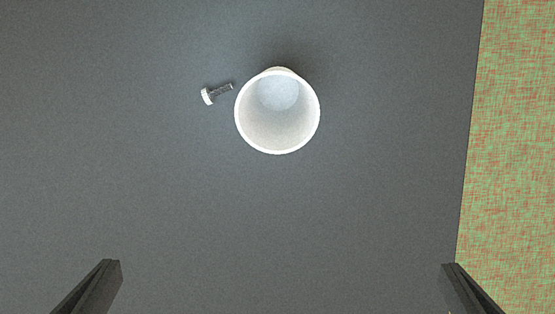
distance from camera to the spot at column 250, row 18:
17.1 inches
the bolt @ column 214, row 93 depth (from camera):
17.7 inches
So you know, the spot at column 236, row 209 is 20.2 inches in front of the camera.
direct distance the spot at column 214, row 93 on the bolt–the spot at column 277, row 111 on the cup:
2.8 inches
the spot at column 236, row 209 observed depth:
20.2 inches
